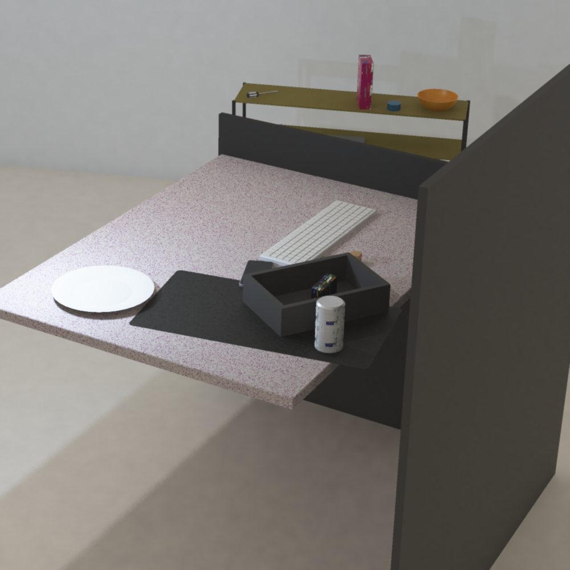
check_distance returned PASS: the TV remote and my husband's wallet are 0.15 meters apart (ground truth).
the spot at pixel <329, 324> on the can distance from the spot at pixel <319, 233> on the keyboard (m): 0.64
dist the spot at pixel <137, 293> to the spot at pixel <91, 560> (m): 0.81
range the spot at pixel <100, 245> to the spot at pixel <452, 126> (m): 2.49
